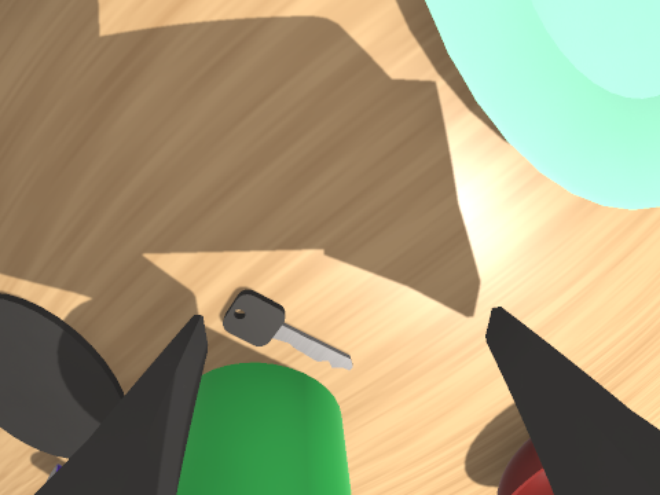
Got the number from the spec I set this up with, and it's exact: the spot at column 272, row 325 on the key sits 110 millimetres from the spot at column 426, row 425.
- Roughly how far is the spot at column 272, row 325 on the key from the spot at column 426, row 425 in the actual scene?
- I'll go with the given 110 millimetres.
